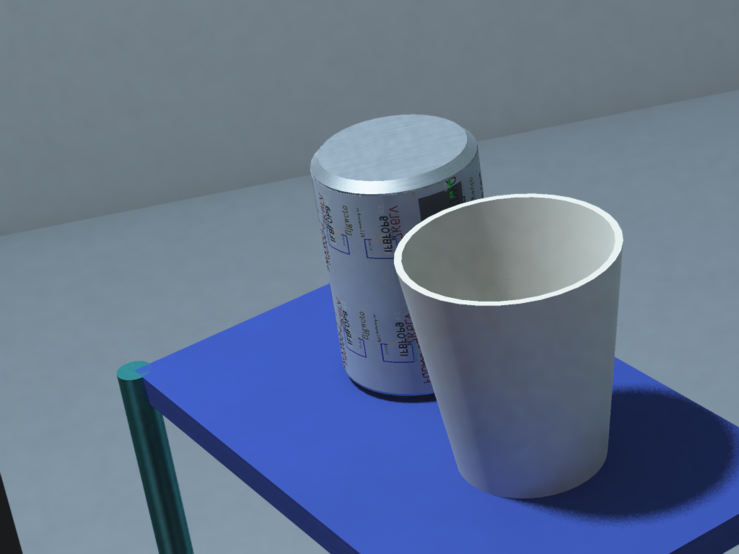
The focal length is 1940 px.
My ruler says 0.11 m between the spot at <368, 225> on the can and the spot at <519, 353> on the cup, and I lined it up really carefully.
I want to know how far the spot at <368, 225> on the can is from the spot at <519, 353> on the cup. The 3D distance between the spot at <368, 225> on the can and the spot at <519, 353> on the cup comes to 0.11 m.
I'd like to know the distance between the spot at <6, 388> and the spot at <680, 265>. Going straight from the spot at <6, 388> to the spot at <680, 265> covers 1.385 m.
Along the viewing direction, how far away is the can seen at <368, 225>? Along the camera's viewing axis, the can seen at <368, 225> is 0.818 m out.
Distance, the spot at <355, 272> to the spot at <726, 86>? Measured point to point, the spot at <355, 272> and the spot at <726, 86> are 3.921 m apart.
